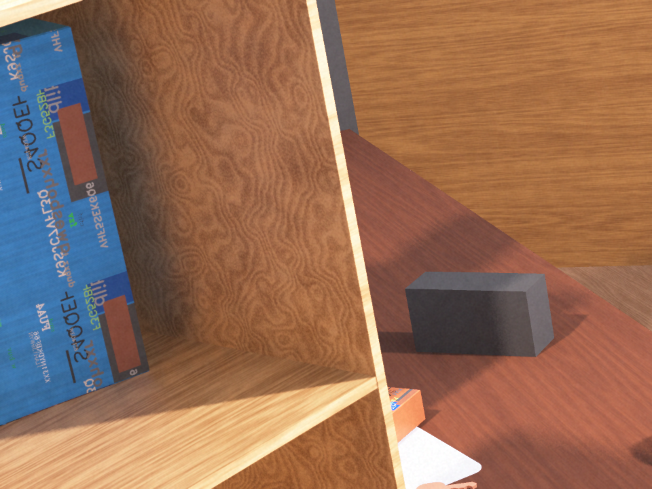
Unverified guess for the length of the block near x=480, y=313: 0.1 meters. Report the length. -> 0.13 meters.
